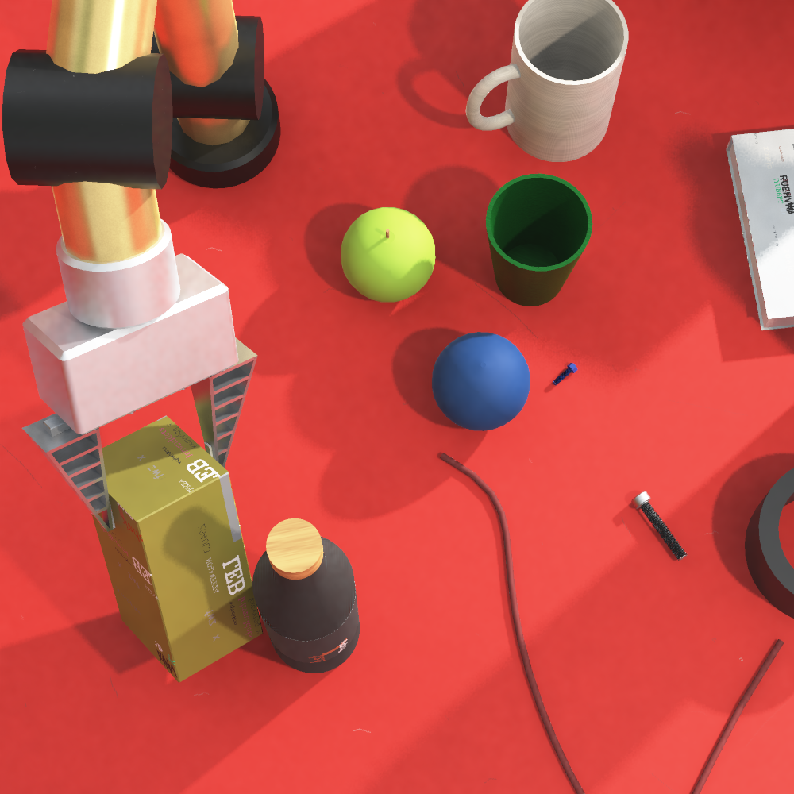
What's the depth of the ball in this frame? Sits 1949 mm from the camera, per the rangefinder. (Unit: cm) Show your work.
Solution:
Depth ≈ 194.9 cm, as given
No estimate is needed, so the answer is 194.9 cm.
